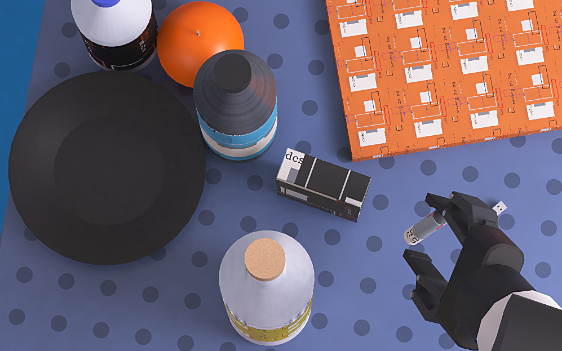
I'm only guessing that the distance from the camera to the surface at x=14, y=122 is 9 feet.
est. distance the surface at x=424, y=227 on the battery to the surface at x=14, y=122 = 3 feet
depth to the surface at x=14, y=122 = 8 feet
